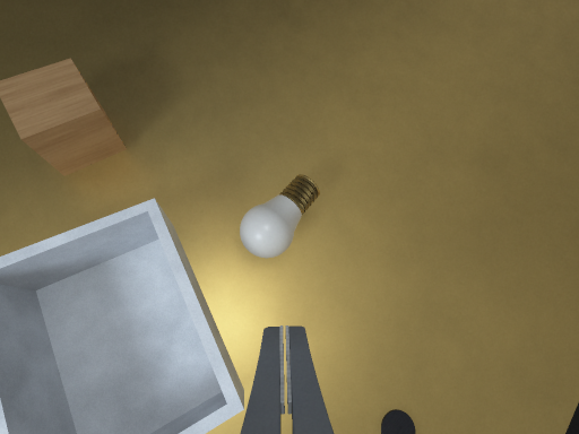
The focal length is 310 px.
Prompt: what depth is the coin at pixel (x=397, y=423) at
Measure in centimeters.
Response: 22.2

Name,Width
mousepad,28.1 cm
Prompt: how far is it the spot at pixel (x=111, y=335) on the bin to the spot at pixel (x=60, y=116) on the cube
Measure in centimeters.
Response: 15.7

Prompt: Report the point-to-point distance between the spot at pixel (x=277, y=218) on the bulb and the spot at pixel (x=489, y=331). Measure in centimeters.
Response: 20.4

